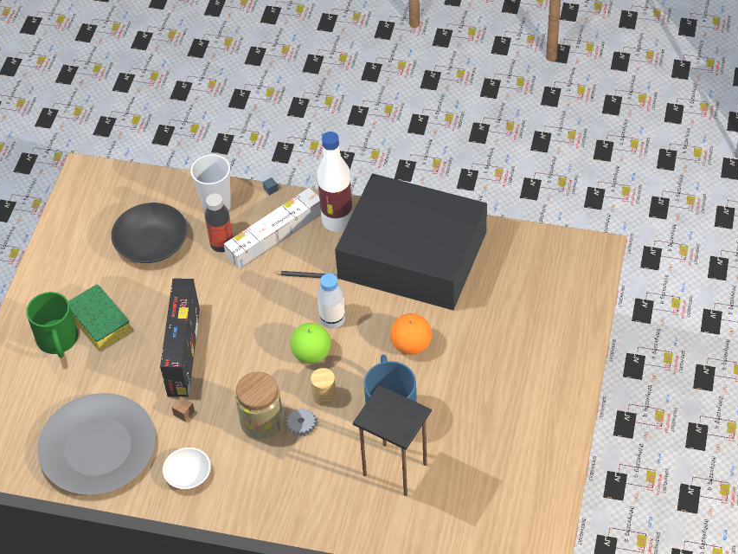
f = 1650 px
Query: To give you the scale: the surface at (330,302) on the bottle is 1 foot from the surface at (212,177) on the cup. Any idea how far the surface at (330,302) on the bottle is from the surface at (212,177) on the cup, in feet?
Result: 1 foot
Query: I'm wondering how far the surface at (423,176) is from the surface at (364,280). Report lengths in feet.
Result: 2.8 feet
